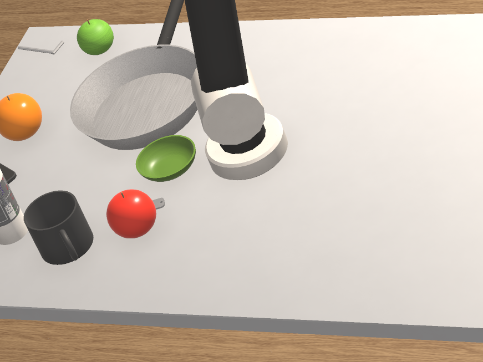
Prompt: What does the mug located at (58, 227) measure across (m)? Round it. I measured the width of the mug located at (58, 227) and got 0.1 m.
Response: 0.1

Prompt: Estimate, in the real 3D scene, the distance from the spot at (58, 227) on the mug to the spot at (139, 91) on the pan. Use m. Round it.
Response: 0.5

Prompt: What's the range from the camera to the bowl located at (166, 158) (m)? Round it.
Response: 3.9

